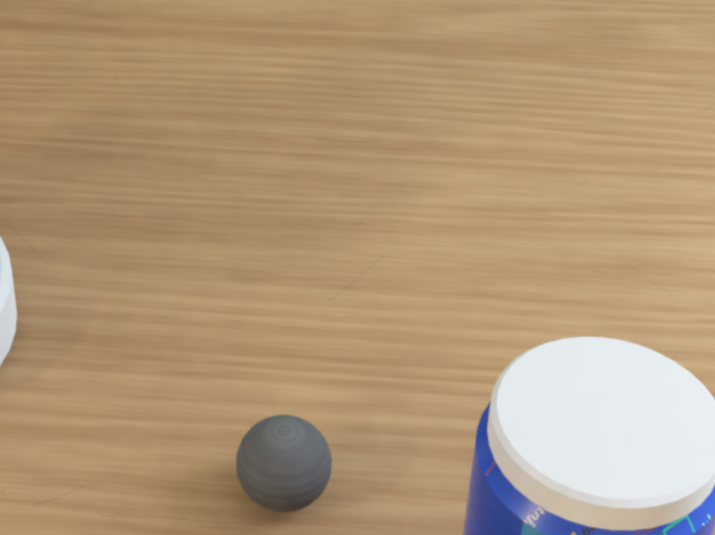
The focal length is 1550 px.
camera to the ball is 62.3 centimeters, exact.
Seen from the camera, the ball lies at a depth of 62.3 centimeters.
